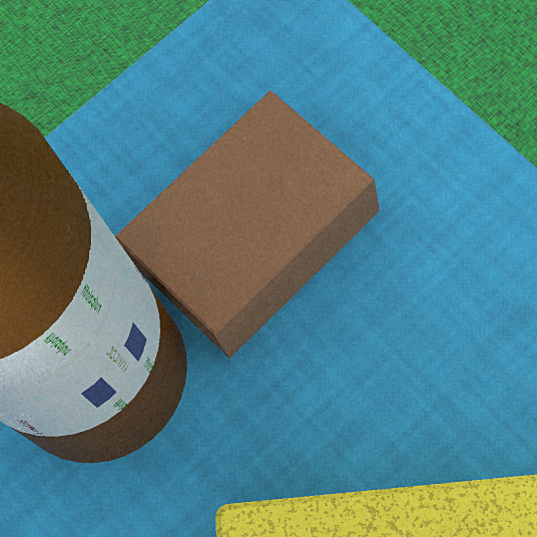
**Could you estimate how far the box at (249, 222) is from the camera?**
around 398 mm

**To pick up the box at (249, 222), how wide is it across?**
around 71 mm

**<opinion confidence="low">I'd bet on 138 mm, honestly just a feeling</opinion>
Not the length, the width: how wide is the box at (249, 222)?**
around 71 mm

